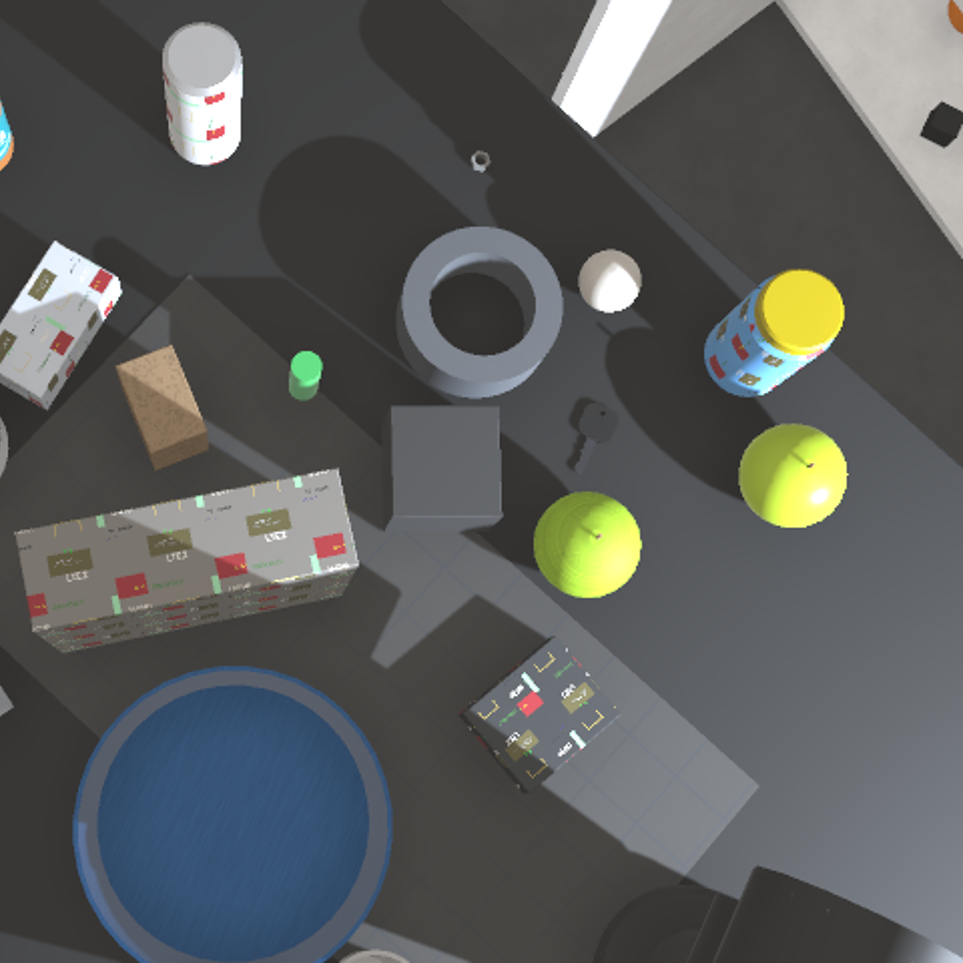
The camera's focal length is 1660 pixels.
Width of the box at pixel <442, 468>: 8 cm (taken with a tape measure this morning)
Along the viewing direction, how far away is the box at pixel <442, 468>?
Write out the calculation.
Actual size = 8.0 cm, as given
Edge pixels: (384, 468), (500, 468)
Apparent size = 500 - 384 = 116 px
Depth = focal length * actual size / apparent size = 1660 * 8.0 / 116 = 114.5 cm
